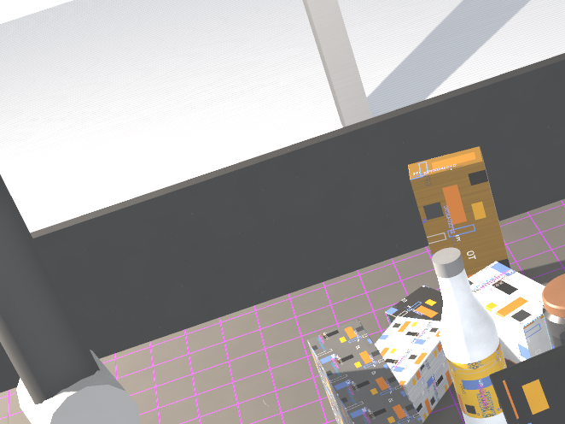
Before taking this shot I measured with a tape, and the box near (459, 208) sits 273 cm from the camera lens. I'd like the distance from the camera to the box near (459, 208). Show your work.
Distance from the camera ≈ 273.0 cm (given)
No estimate is needed, so the answer is 273.0 cm.
